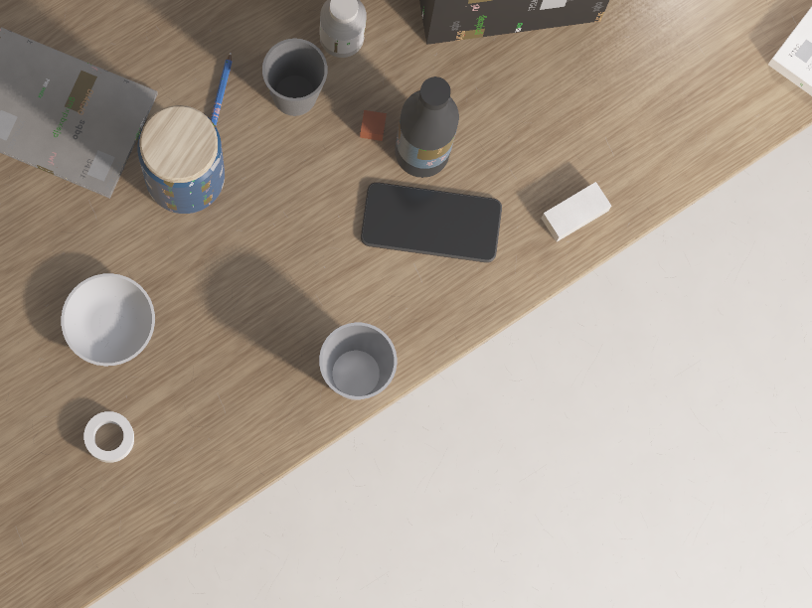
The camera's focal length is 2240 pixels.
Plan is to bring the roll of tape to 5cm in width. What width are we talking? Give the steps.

Distance ~ 234.2 cm
Edge pixels: (87, 447), (130, 426)
Size in pixels = sqrt((130 - 87)**2 + (447 - 426)**2) = 48 px
Actual size = distance * size in pixels / focal length = 234.2 * 48 / 2240 = 5.0 cm
